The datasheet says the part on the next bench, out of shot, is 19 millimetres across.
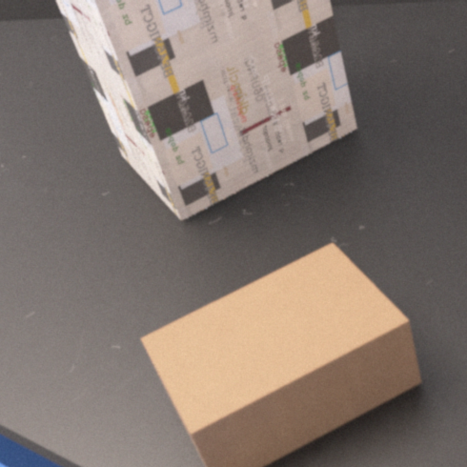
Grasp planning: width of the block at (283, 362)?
62 millimetres
